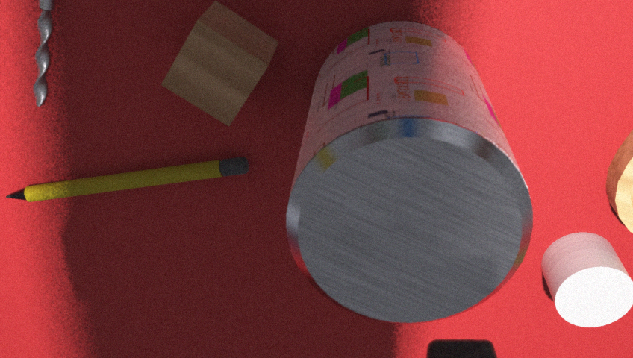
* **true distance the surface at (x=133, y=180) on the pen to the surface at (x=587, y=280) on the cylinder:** 21.7 centimeters
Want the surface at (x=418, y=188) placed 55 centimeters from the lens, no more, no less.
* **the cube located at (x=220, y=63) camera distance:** 25 centimeters
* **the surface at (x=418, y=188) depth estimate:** 18.1 centimeters
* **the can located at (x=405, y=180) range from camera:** 18 centimeters
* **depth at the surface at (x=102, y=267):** 34.5 centimeters
